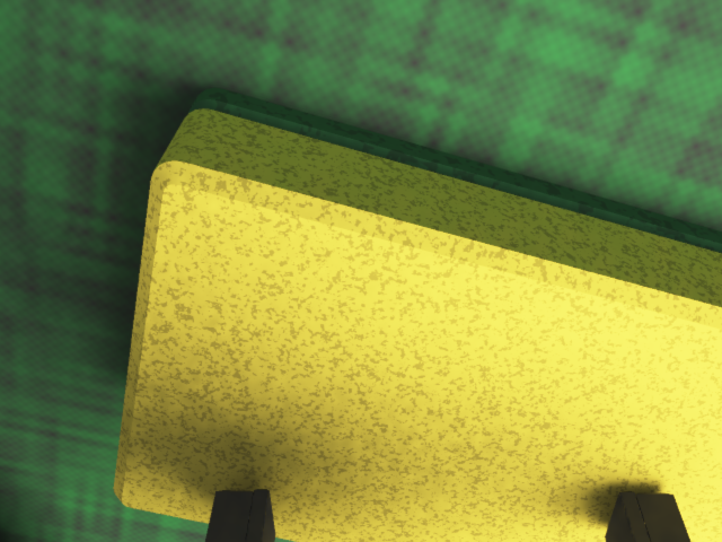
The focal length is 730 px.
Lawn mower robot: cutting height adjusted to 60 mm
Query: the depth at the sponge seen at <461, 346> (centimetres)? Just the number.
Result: 9.8
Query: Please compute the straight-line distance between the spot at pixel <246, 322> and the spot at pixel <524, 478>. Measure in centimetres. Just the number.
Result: 5.1
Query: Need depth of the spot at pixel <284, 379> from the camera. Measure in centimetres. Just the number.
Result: 10.4
